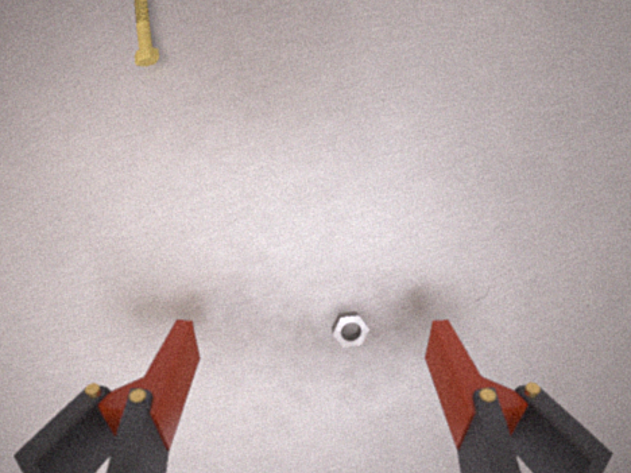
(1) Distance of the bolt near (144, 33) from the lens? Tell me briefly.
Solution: 12.9 cm, roughly.
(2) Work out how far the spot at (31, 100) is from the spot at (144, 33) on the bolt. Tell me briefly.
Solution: Looks like 6.5 cm.
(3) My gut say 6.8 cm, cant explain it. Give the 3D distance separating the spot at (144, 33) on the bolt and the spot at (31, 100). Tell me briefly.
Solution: Just about 6.5 cm.
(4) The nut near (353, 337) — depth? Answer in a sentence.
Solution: It's about 15.3 cm away.
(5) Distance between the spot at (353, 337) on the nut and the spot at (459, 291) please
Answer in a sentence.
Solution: The distance is about 5.1 cm.
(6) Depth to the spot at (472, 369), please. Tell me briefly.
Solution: Roughly 10.4 cm.
